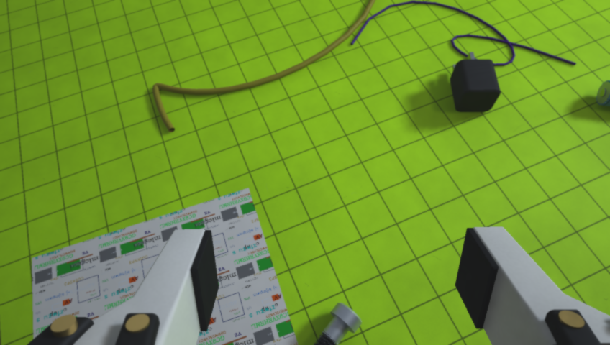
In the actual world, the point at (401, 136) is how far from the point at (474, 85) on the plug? Roughly 0.088 m
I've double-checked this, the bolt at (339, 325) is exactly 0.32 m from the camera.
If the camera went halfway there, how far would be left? 0.16 m
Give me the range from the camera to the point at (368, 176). Roughly 0.405 m
